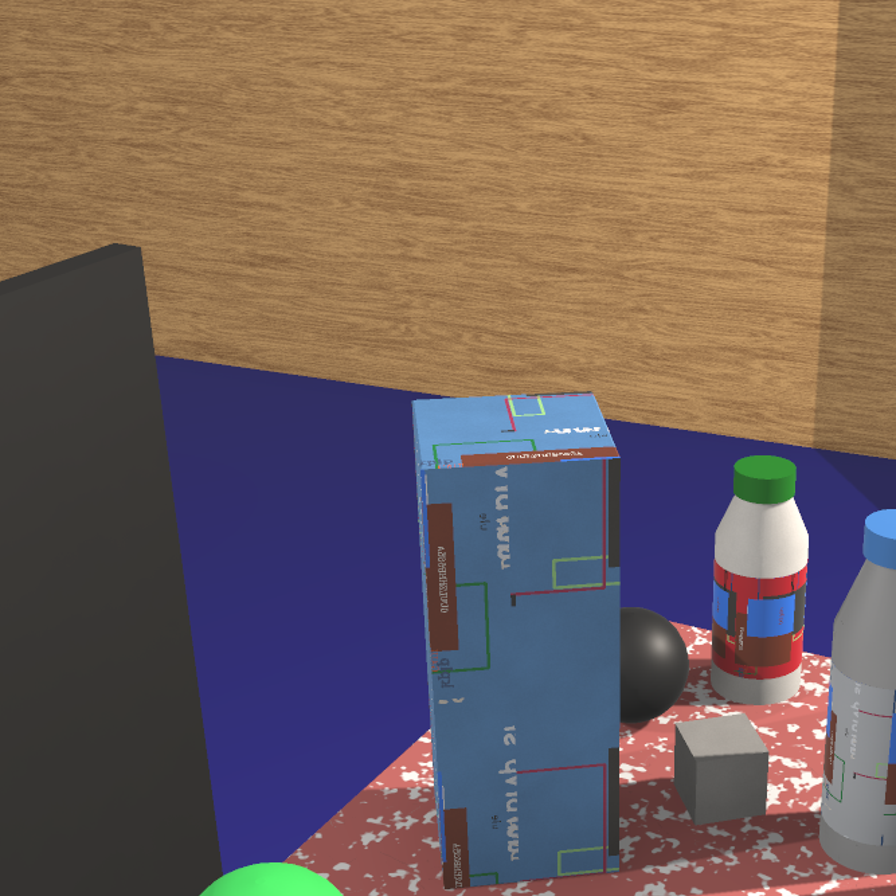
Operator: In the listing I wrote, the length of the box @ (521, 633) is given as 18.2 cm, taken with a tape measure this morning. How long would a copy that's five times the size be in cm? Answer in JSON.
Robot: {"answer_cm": 91}
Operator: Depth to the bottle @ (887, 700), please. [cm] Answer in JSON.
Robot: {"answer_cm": 58}
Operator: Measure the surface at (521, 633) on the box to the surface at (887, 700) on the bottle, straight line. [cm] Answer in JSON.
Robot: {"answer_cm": 13.5}
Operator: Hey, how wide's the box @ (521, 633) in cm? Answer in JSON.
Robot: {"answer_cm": 6.7}
